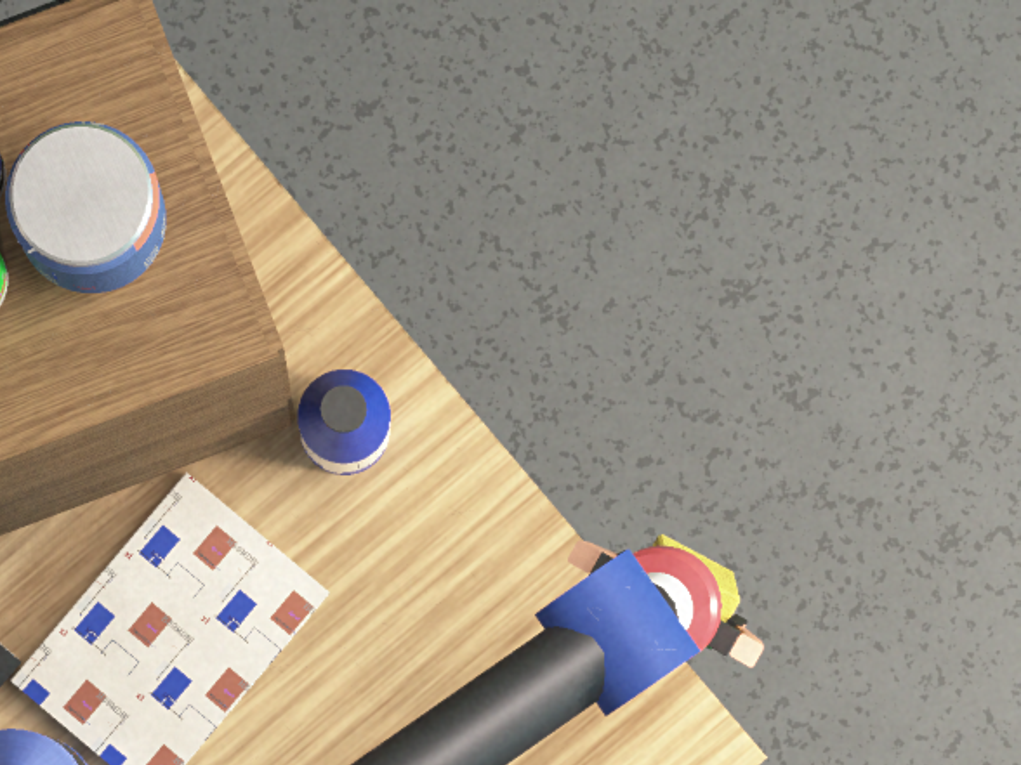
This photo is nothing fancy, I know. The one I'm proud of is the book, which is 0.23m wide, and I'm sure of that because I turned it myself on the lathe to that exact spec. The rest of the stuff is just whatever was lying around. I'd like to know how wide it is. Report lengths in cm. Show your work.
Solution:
Actual size = 23.0 cm (as stated)
There's nothing to calculate: the width is 23.0 cm.
